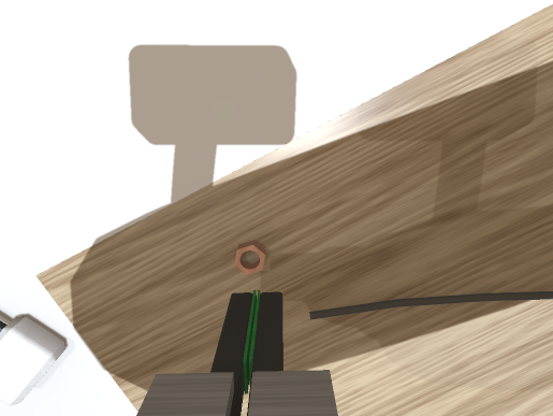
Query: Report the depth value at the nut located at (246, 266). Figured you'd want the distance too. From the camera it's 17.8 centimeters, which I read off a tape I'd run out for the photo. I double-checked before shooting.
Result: 17.8 centimeters.
